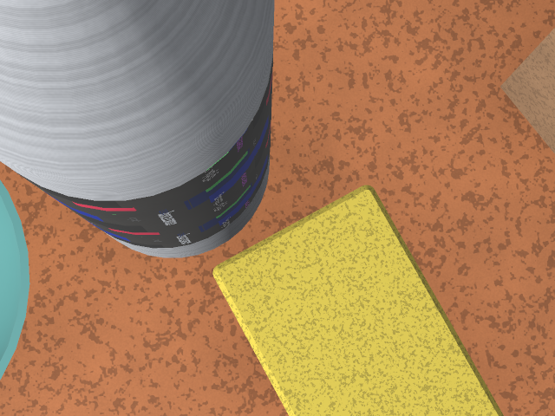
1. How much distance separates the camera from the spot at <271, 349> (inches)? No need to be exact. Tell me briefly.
13 inches, roughly.
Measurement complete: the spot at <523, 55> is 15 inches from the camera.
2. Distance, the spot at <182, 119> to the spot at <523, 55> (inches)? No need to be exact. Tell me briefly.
Straight line: 9 inches.
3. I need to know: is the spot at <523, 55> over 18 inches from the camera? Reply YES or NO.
NO
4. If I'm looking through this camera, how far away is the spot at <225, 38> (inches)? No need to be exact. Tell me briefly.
7 inches from the camera.
